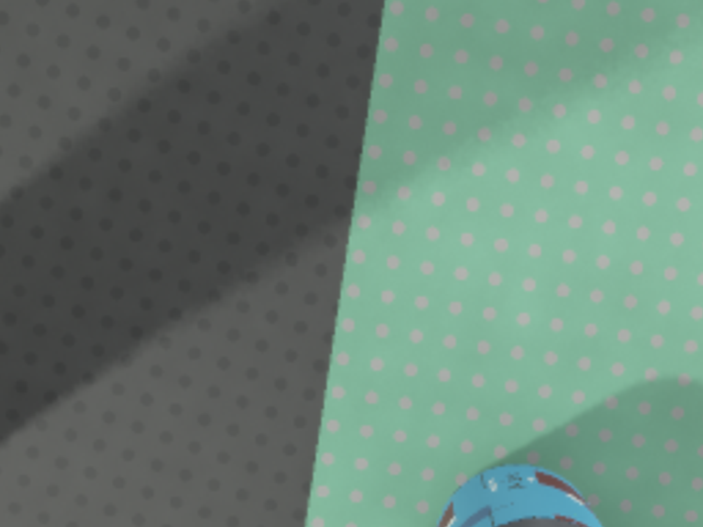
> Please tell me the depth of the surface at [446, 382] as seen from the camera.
0.526 meters.
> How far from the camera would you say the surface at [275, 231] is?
0.53 meters.
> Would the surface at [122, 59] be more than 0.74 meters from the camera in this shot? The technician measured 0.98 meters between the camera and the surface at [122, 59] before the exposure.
Yep.
